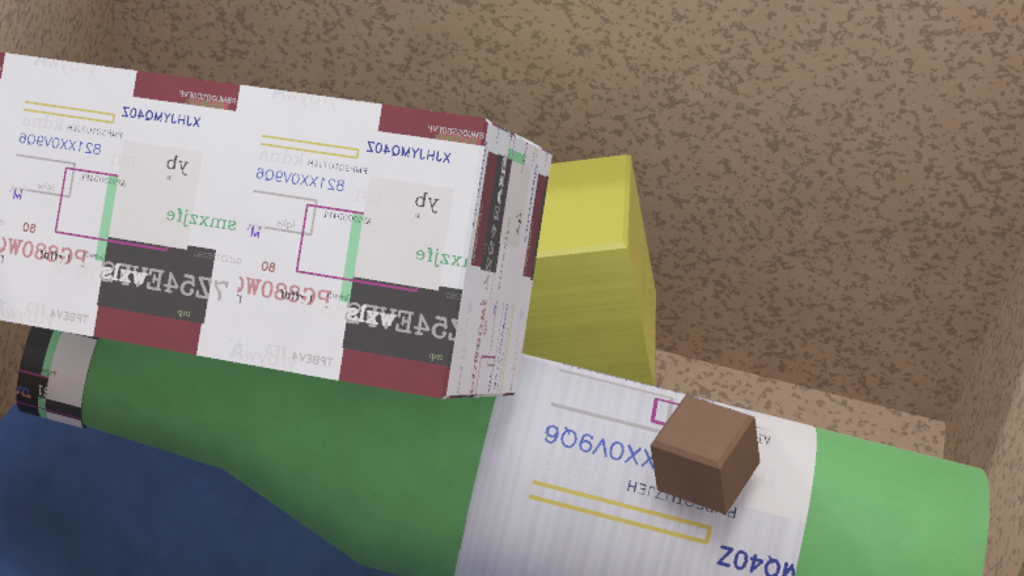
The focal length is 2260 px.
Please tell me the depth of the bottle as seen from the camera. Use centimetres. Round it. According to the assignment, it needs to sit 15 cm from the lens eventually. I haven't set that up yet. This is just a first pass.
53 cm
